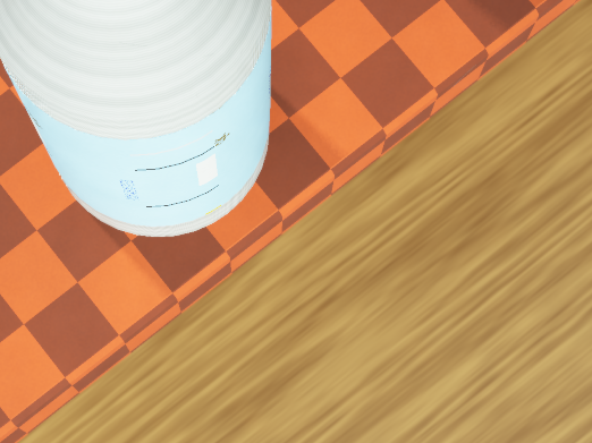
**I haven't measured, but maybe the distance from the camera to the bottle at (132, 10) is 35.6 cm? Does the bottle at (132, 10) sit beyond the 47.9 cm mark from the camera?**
No.

